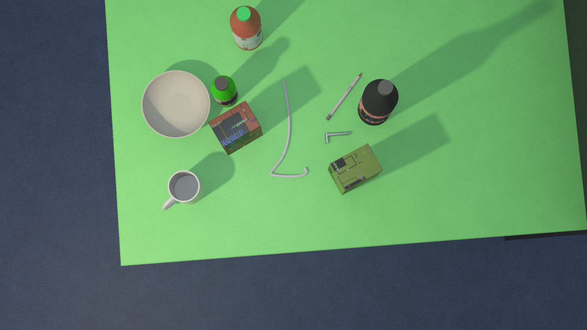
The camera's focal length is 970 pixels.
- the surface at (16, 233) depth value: 3.13 m
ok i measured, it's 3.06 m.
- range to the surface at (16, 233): 3.06 m
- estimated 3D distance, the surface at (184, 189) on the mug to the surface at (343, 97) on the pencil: 0.42 m
